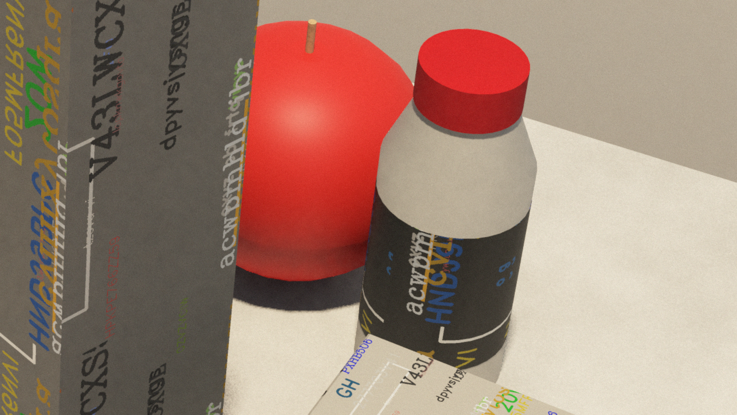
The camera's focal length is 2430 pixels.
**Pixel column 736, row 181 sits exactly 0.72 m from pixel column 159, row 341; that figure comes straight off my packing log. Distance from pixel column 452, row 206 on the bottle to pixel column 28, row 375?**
0.162 m.

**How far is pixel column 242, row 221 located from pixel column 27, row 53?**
0.218 m.

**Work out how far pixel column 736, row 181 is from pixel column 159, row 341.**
0.72 m.

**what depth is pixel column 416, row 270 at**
0.837 m.

